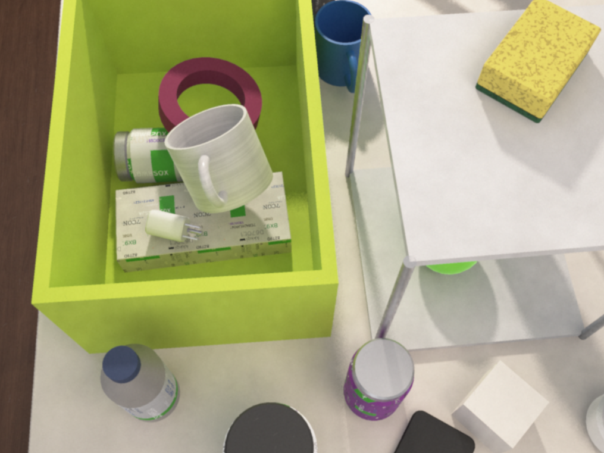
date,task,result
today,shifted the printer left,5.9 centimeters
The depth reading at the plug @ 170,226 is 71.2 centimeters.
